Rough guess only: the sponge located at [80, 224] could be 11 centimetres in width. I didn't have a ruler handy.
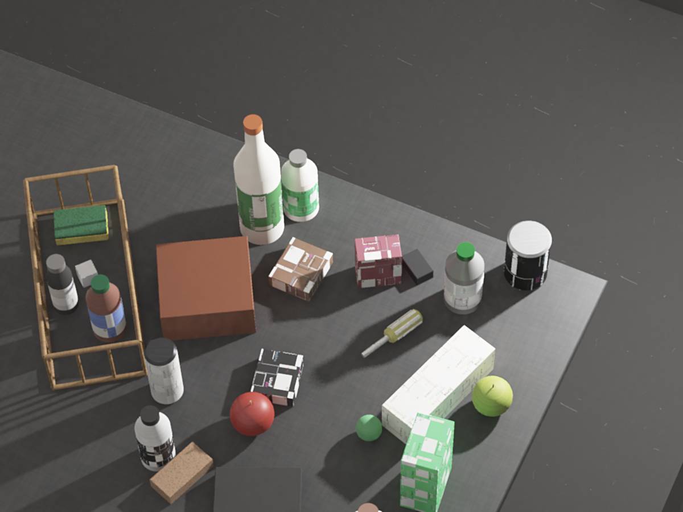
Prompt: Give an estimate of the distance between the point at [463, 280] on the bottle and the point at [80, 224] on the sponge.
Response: My estimate is 68 centimetres.

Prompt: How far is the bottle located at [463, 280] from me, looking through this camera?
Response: 326 centimetres or so.

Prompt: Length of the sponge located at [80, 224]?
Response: It comes to about 9 centimetres.

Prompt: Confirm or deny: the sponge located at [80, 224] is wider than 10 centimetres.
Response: nope

